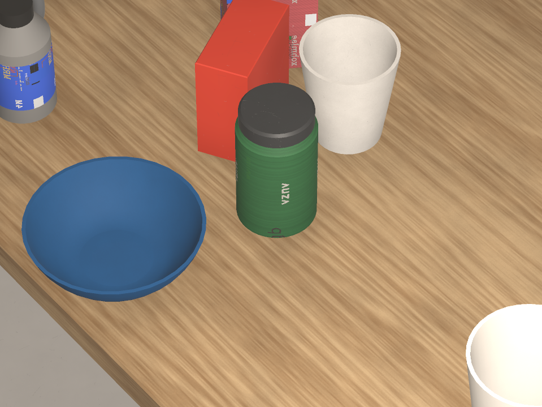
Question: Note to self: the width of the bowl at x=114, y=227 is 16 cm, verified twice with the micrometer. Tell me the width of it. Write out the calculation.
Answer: Physical size ≈ 16.0 cm, as given
There's nothing to calculate: the width is 16.0 cm.
